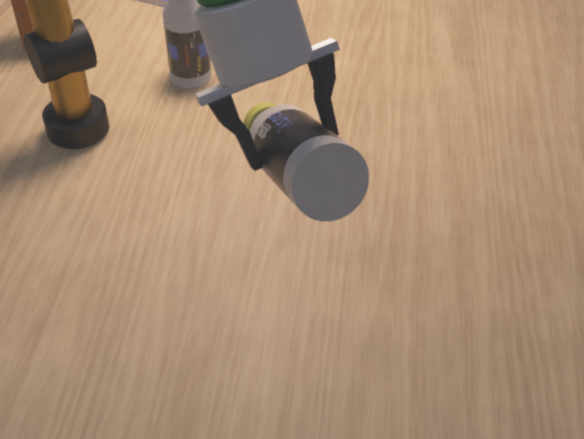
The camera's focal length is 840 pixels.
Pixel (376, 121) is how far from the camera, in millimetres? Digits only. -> 1031
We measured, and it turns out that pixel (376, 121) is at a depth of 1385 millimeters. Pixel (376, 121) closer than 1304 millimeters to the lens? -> no
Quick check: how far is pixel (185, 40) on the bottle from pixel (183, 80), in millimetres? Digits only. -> 79
